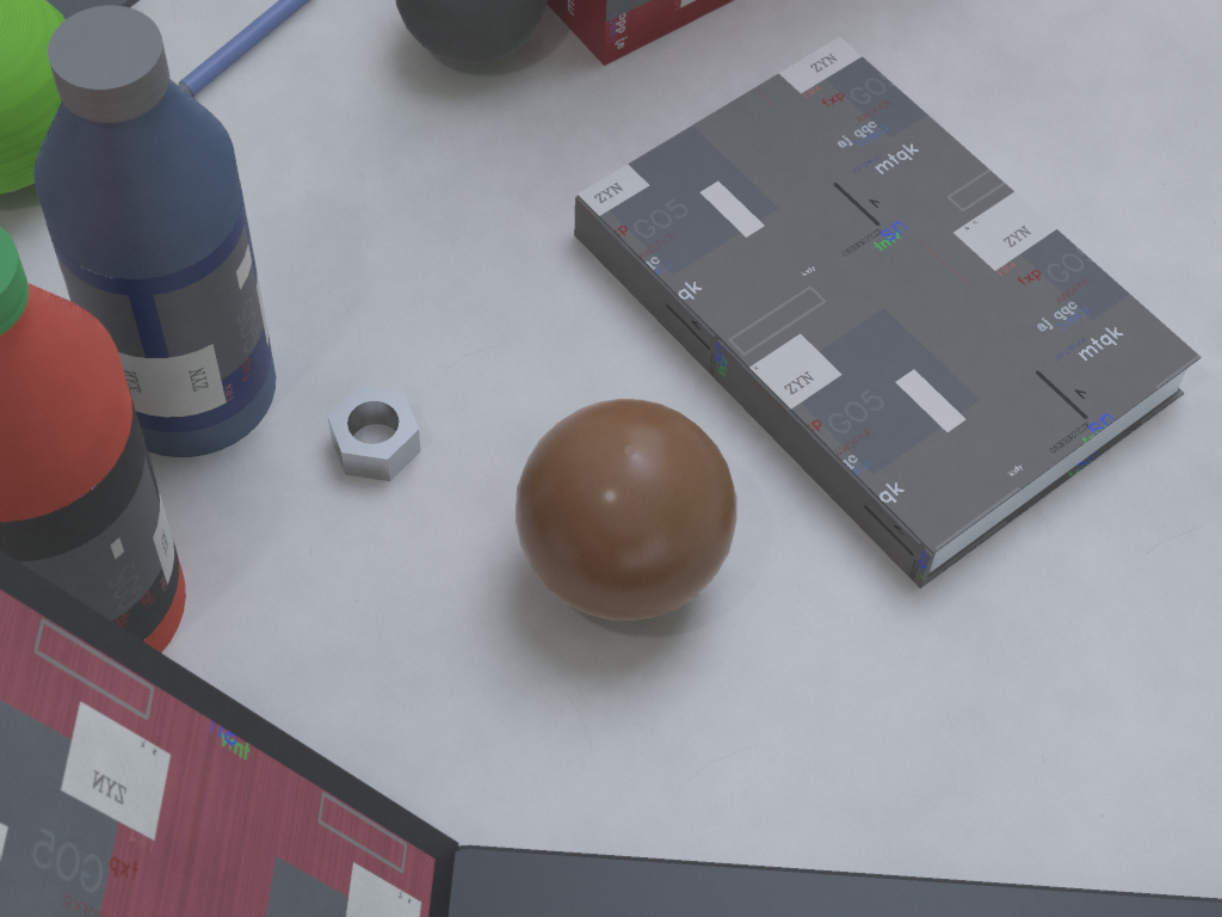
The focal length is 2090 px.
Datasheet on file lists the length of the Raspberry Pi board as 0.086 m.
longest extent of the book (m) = 0.177
